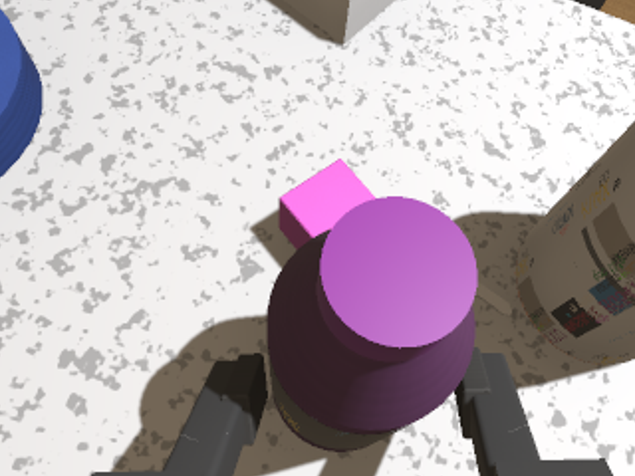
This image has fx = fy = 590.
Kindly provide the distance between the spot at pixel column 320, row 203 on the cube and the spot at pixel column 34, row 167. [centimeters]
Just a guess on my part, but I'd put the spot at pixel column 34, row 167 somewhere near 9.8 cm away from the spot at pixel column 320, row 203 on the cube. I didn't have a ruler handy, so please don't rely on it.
11.6
